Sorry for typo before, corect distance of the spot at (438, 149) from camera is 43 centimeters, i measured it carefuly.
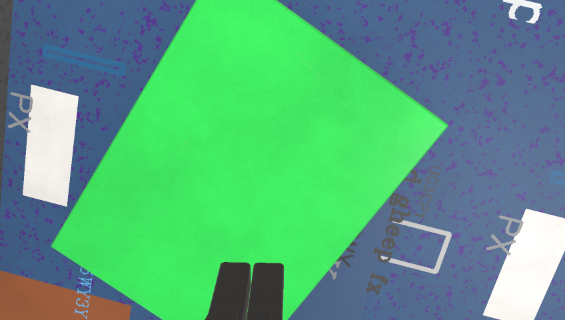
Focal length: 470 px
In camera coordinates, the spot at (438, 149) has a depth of 43 centimeters.
